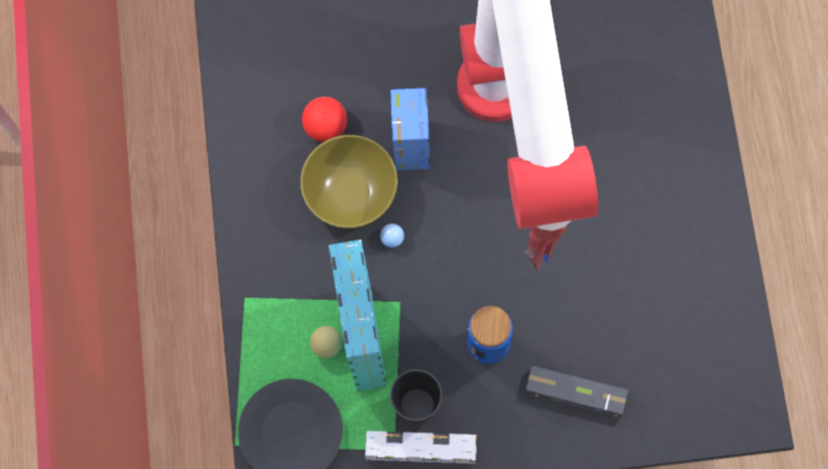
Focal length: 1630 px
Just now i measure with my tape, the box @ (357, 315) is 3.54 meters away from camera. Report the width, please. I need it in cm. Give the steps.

Depth = 354.0 cm (your figure)
Edge pixels: (341, 318), (374, 312)
Apparent span = √((374 - 341)² + (318 - 312)²) = 34 px
Real span = depth · apparent span / focal length = 354.0 · 34 / 1630 = 7.4 cm
